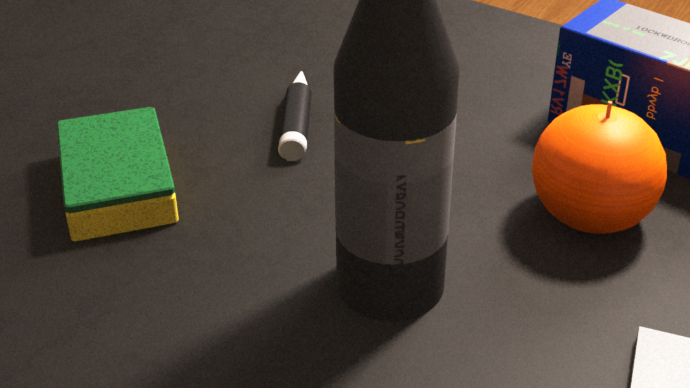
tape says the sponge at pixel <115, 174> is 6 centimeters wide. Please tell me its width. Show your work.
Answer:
Real size: about 6.0 cm, as given
So the width is 6.0 cm.
